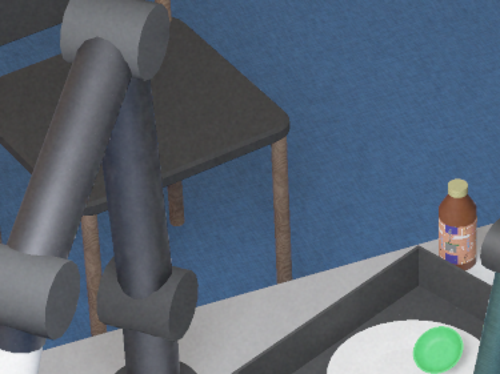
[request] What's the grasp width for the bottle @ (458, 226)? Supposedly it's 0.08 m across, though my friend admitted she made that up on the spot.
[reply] 0.06 m
